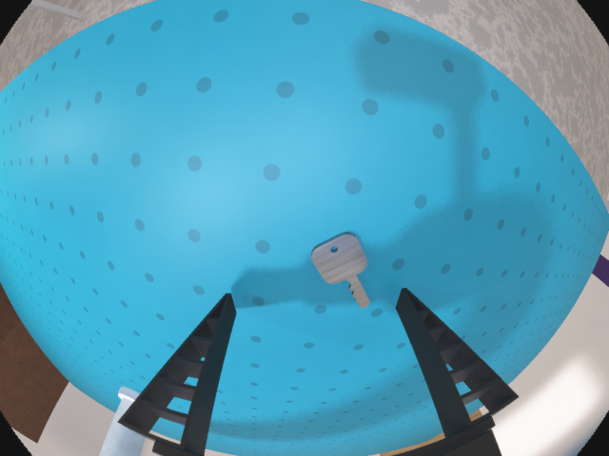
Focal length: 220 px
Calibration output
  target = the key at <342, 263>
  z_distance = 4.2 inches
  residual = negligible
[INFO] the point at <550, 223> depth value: 4.2 inches
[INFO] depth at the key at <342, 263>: 4.2 inches
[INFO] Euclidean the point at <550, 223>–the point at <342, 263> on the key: 7.8 inches
